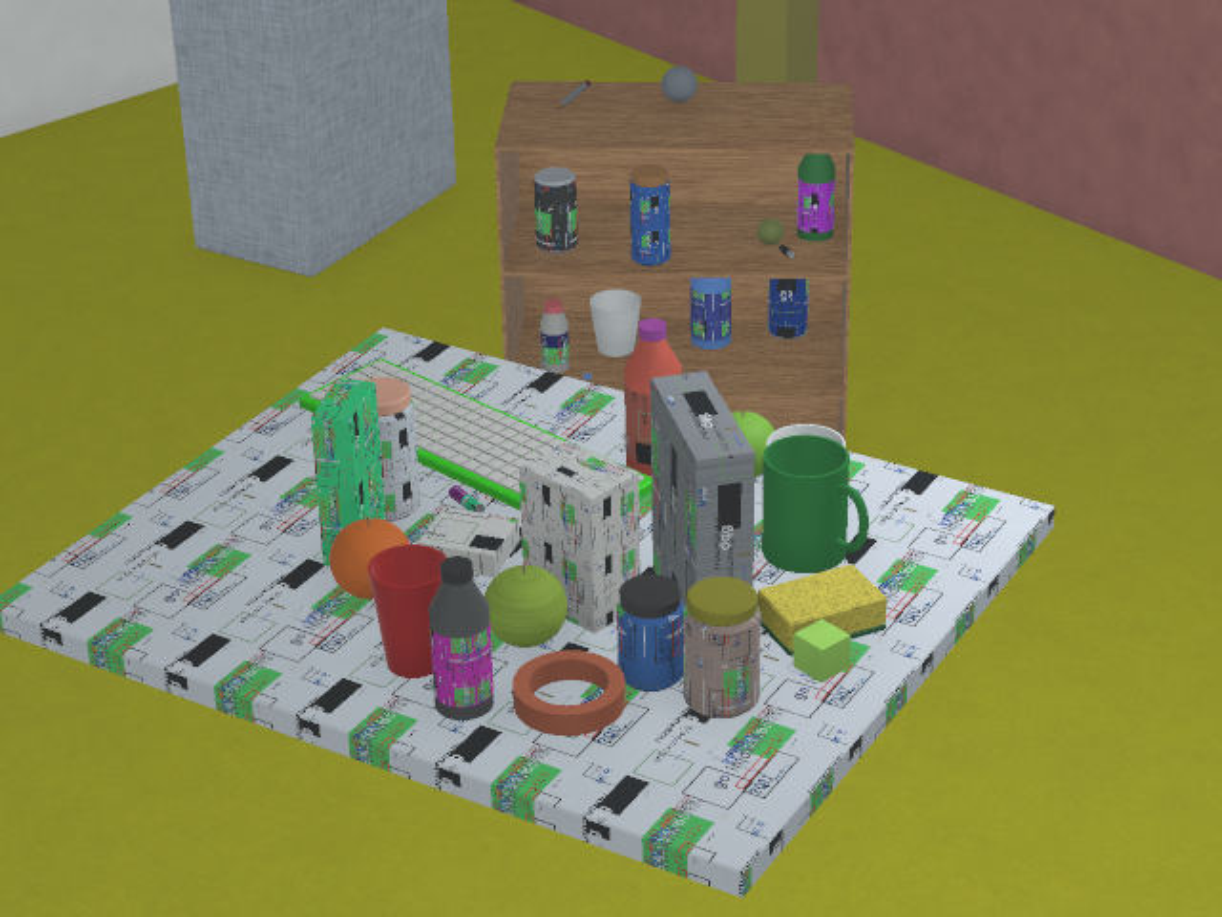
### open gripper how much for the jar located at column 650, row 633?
Roughly 0.2 ft

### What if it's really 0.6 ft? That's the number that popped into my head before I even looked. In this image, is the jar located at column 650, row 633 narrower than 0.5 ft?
Yes

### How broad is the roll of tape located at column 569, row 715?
Roughly 0.3 ft

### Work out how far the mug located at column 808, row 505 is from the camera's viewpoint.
Roughly 8.7 ft

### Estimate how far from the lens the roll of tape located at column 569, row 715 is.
Roughly 8 ft

